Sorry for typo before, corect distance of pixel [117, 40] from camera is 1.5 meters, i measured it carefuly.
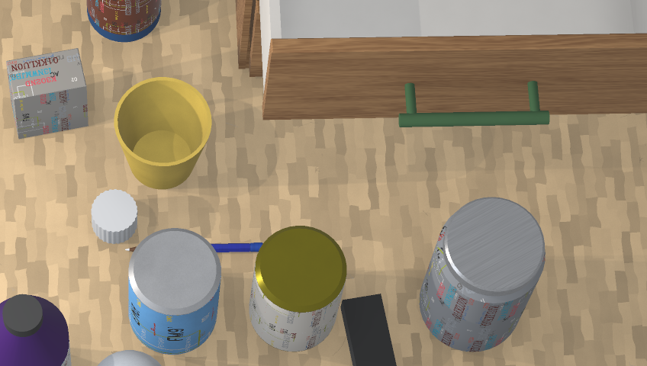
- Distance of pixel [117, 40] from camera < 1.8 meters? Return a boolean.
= True
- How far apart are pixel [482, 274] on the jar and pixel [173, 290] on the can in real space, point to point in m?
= 0.2
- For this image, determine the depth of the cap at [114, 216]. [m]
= 1.4
